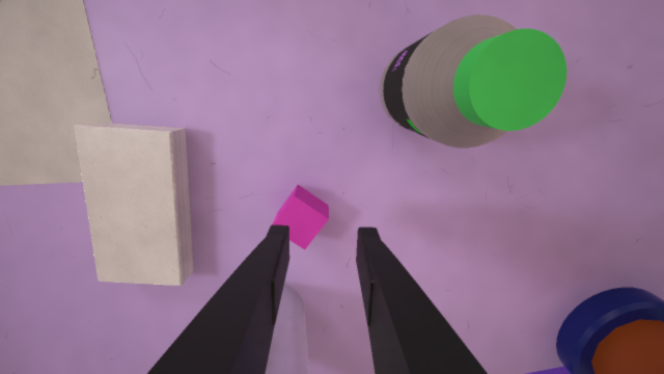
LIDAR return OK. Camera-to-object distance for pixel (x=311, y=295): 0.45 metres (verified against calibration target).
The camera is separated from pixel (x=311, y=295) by 0.45 metres.
